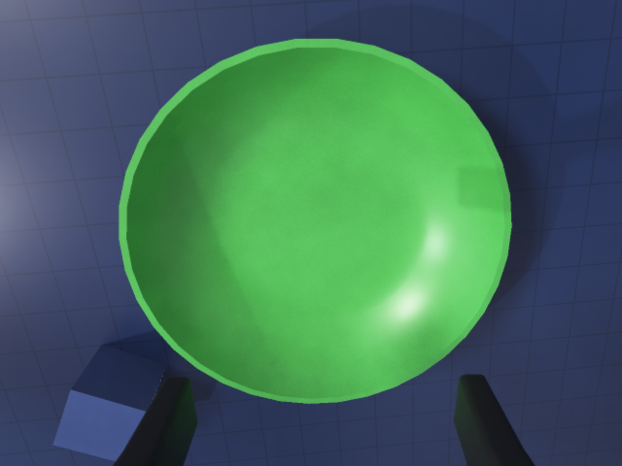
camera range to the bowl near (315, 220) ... 23 centimeters
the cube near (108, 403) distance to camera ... 23 centimeters
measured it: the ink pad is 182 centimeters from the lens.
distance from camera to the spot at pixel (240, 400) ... 27 centimeters
